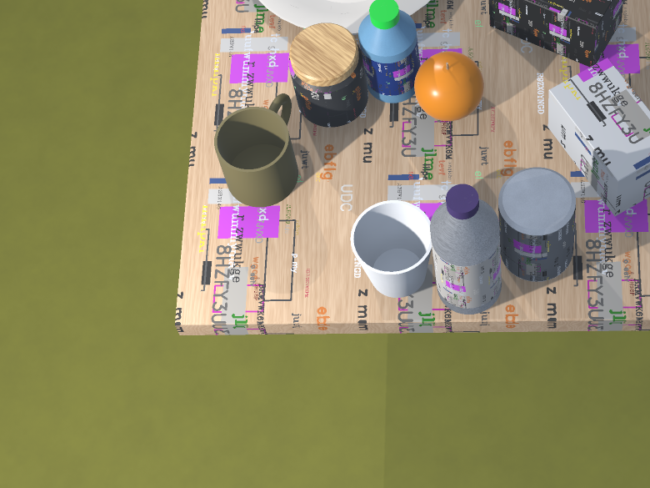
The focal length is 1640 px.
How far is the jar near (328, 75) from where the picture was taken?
1.66 m.
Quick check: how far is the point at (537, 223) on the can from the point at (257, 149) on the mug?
0.34 m.
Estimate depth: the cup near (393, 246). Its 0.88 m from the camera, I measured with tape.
0.88 m.
